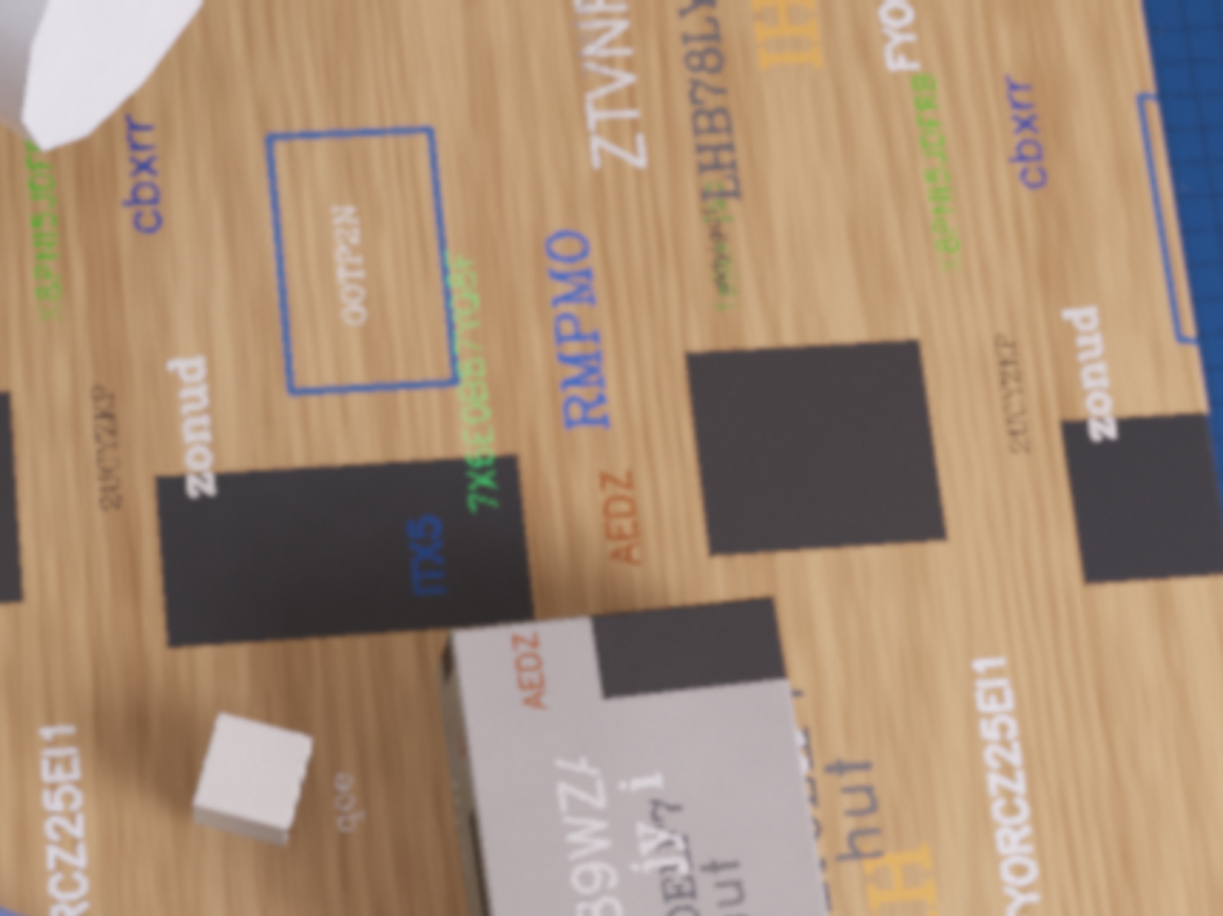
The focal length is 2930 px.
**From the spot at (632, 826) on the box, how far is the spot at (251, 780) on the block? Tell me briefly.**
7.8 centimeters

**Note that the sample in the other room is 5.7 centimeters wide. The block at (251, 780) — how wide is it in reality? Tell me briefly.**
Around 1.9 centimeters across.

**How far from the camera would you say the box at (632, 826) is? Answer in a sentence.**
It's 58.7 centimeters away.

